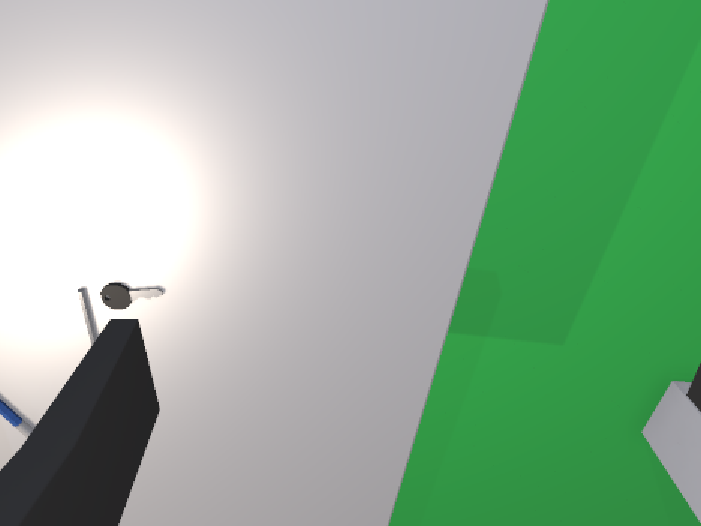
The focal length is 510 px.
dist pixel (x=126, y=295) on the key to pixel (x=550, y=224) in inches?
37.2 inches

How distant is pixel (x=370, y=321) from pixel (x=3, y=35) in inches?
10.9 inches

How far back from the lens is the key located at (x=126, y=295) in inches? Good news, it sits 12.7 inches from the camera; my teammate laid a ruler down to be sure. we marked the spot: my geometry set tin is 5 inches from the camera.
12.7 inches

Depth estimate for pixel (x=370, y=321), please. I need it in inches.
13.4 inches

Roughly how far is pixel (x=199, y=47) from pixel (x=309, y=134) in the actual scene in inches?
2.8 inches

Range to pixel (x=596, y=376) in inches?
48.5 inches

